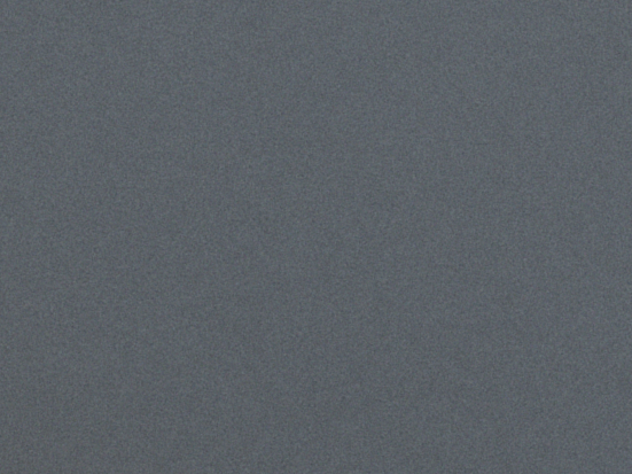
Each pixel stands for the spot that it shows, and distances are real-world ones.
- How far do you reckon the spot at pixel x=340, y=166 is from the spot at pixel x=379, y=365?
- Going straight from the spot at pixel x=340, y=166 to the spot at pixel x=379, y=365 covers 2.4 cm.
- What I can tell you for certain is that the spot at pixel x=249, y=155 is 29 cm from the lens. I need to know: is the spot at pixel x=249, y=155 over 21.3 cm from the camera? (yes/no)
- Yes
